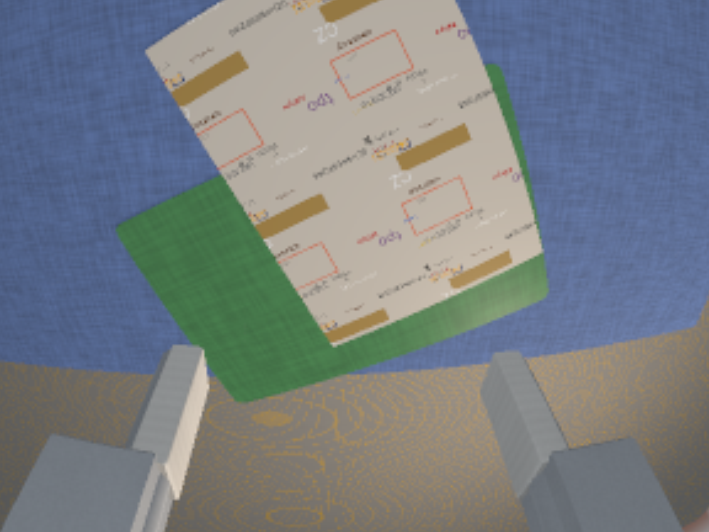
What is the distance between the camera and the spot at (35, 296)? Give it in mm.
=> 348 millimeters from the camera.
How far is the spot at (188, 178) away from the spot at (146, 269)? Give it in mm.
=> Around 94 millimeters, point to point.
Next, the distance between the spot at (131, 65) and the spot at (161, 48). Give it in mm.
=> Just about 26 millimeters.
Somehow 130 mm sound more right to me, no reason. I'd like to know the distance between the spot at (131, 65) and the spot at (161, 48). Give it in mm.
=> 26 millimeters or so.
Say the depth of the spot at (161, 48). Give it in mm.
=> Its depth is about 255 millimeters.
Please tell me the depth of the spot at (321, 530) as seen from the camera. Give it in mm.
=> That's 2211 millimeters.
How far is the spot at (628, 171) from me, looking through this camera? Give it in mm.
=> 340 millimeters from the camera.
